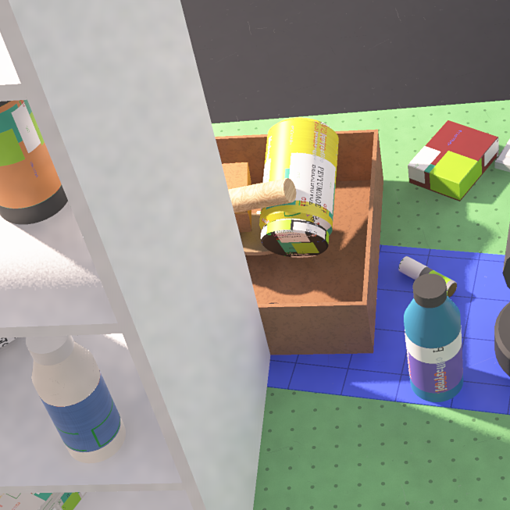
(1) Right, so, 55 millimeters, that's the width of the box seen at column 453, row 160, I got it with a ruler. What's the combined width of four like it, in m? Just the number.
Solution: 0.22
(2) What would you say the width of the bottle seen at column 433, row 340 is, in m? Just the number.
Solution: 0.038
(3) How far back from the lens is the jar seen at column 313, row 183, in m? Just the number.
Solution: 0.839
